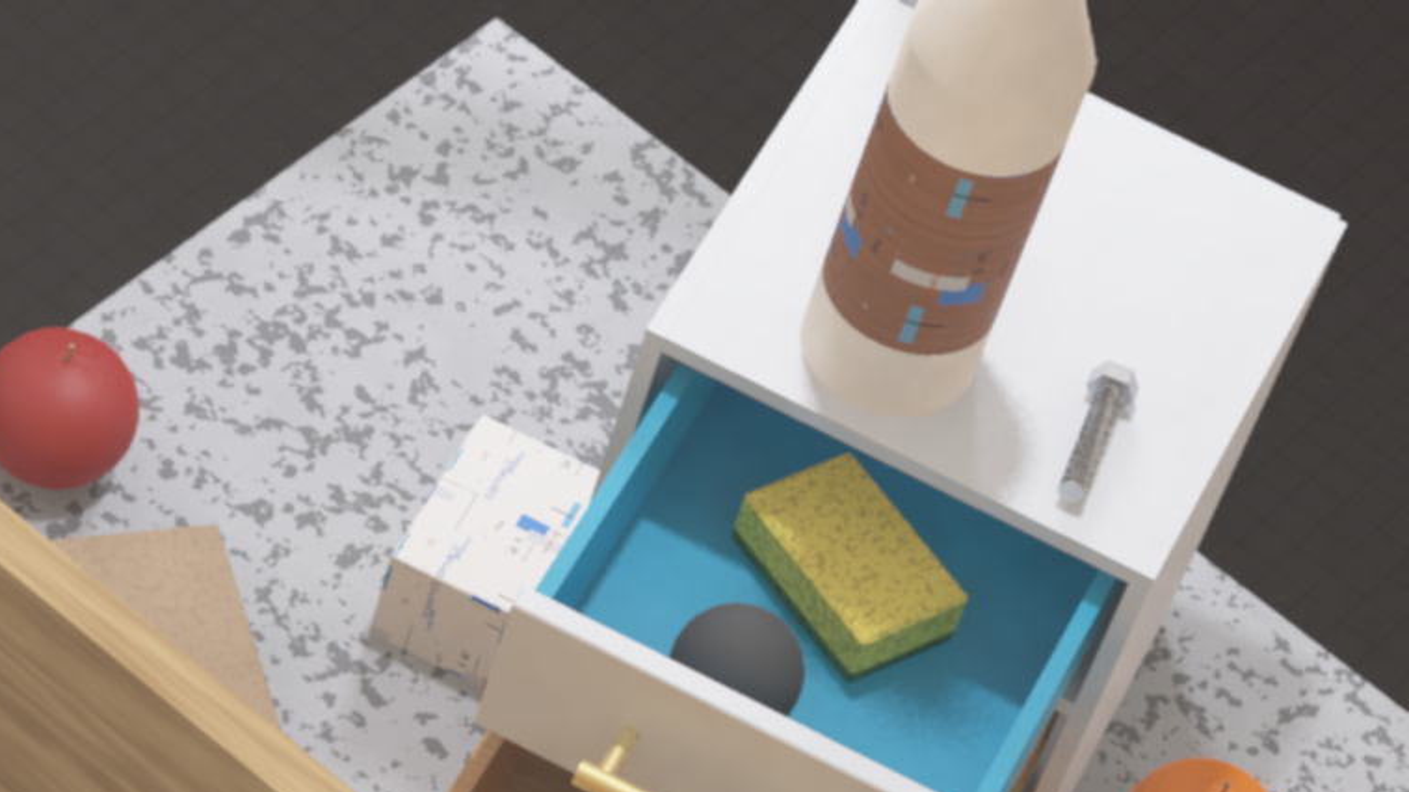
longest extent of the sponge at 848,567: 0.1 meters
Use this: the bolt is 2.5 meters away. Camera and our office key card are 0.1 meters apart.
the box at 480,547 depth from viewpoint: 2.7 meters
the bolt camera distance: 2.5 meters
